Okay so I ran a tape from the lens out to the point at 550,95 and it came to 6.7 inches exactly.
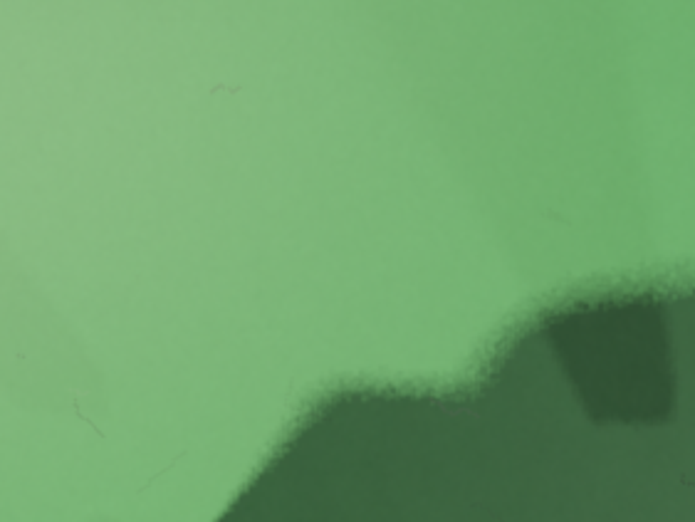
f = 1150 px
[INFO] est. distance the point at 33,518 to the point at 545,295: 3.8 inches
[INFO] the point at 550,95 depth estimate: 6.7 inches
